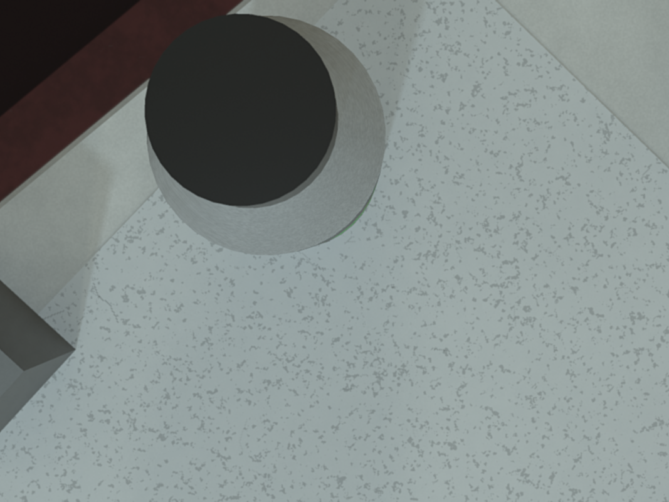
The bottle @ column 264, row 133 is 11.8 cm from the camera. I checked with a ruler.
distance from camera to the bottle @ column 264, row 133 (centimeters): 11.8
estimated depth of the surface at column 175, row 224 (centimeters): 22.3
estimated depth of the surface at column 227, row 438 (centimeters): 22.3
